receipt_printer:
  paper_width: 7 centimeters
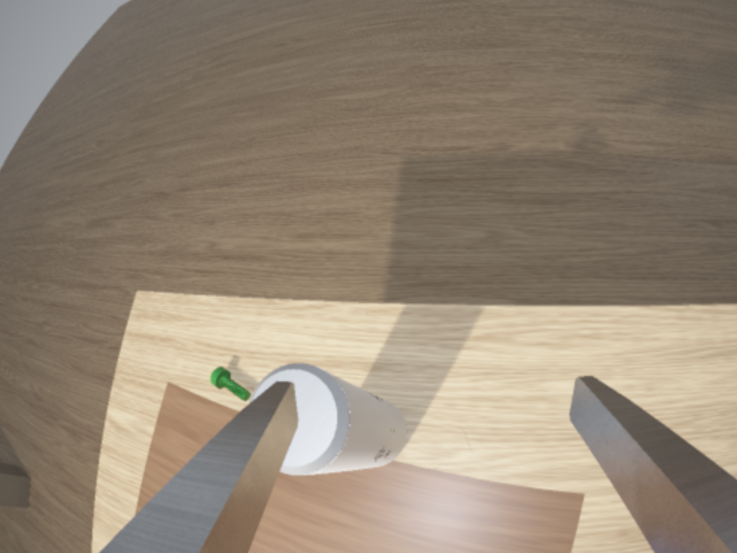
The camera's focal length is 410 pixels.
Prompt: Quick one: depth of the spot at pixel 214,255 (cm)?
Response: roughly 138 centimeters

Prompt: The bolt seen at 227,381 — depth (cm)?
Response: roughly 33 centimeters

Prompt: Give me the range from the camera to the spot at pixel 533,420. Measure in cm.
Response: roughly 26 centimeters

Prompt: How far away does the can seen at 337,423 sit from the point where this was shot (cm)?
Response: roughly 17 centimeters

